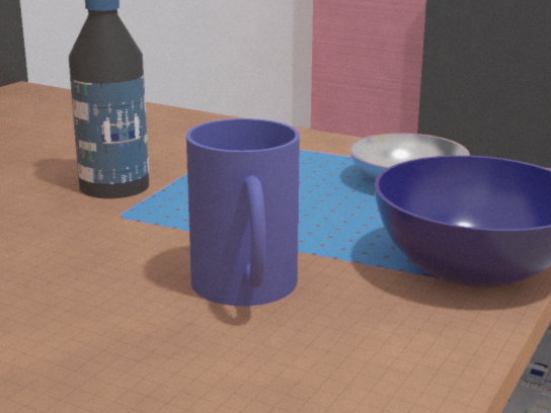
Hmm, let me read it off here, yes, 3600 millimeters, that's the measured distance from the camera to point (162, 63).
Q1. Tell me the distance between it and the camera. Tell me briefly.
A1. 3600 millimeters, going by the figure you gave.

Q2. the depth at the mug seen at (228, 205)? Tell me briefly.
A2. That's 705 millimeters.

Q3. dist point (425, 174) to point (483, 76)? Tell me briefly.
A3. 1861 millimeters

